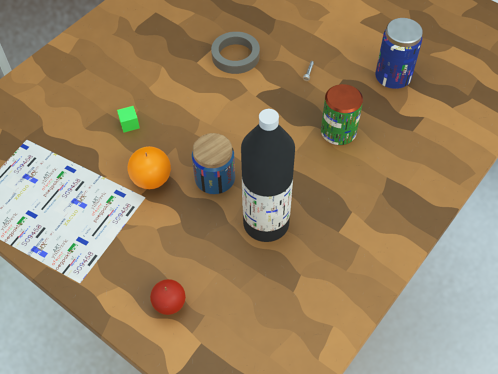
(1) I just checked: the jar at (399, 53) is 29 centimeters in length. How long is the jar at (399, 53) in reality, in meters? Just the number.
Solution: 0.29
